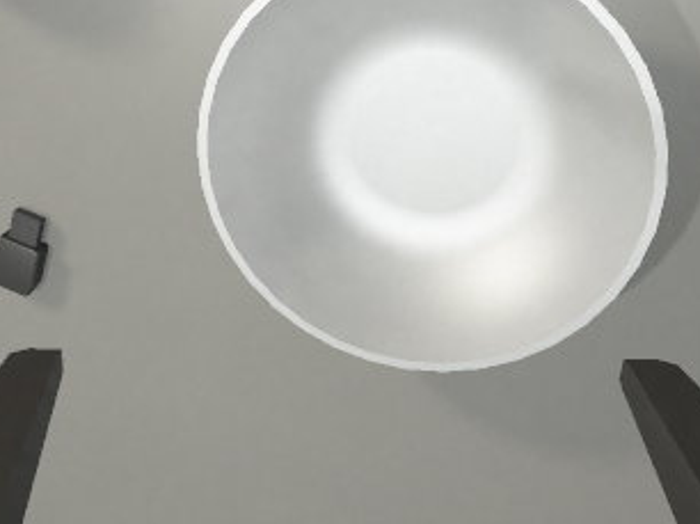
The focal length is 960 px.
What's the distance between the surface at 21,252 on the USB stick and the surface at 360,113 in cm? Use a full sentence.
The distance from the surface at 21,252 on the USB stick to the surface at 360,113 is 14.6 cm.
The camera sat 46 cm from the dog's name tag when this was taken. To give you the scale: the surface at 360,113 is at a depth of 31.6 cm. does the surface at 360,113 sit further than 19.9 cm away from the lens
Yep.
